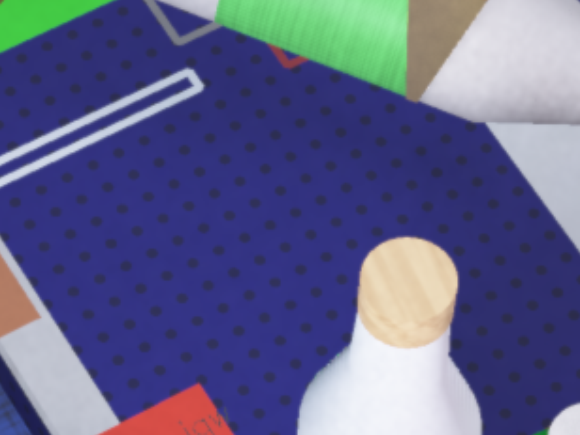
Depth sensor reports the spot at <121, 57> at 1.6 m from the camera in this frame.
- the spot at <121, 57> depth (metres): 1.6
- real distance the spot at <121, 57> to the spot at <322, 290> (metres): 0.14
